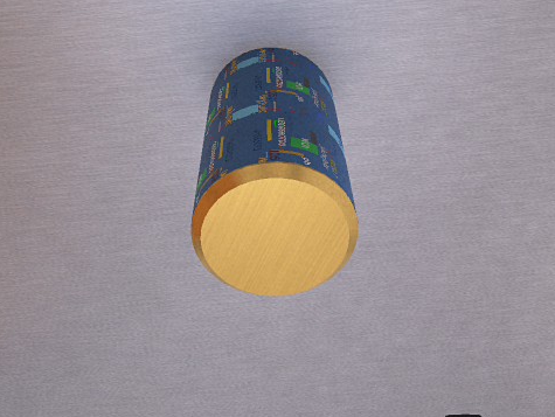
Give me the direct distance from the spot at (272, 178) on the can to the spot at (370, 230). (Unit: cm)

18

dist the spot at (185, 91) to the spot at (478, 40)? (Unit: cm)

15.7

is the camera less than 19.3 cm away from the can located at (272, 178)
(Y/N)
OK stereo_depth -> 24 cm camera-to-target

N

